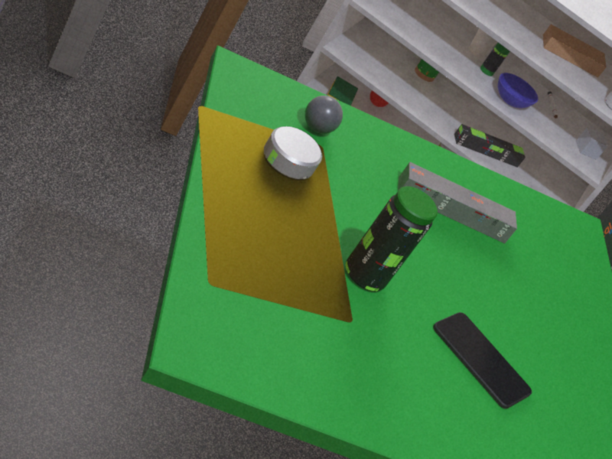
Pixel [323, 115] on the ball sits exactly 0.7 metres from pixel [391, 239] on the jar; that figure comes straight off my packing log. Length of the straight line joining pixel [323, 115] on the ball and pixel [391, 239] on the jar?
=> 0.7 metres
